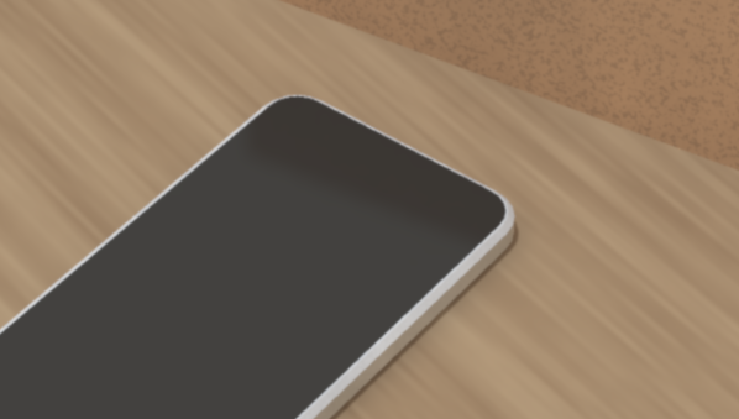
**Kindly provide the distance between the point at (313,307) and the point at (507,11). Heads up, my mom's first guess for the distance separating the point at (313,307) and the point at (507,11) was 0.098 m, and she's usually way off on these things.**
The 3D distance between the point at (313,307) and the point at (507,11) comes to 0.097 m.

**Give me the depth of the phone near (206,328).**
The distance between the lens and the phone near (206,328) is 0.658 m.

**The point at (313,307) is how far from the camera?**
Along the camera's viewing axis, the point at (313,307) is 0.662 m out.

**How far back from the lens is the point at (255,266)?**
Seen from the camera, the point at (255,266) lies at a depth of 0.672 m.

